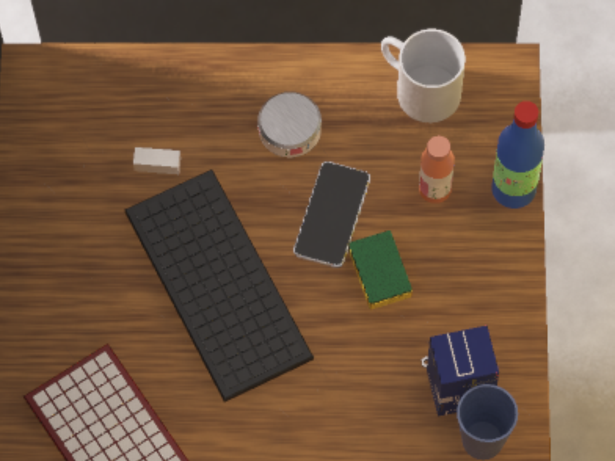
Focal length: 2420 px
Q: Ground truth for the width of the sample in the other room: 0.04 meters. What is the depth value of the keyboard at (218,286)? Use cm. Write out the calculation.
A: Actual size ≈ 12.8 cm
Endpoints: (174, 308), (261, 262)
Apparent size = √((261 − 174)² + (308 − 262)²) = 98 px
Depth = focal length × actual size ÷ apparent size = 2420 × 12.8 ÷ 98 = 316.1 cm
